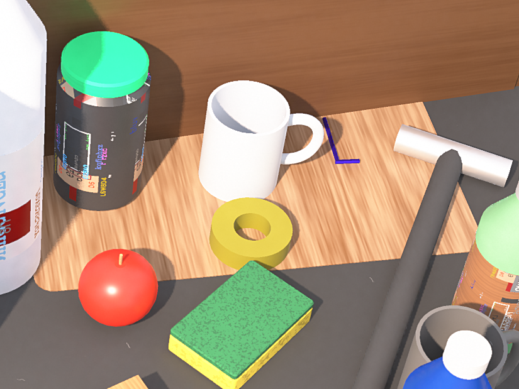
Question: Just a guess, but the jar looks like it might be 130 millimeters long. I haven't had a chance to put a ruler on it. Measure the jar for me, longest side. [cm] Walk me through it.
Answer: Depth ≈ 112.9 cm
Endpoints: (98, 210), (105, 32)
Apparent size = √((105 - 98)² + (210 - 32)²) = 178 px
Focal length ≈ 1350 px
True size = depth × apparent size / focal length = 112.9 × 178 / 1350 = 14.9 cm
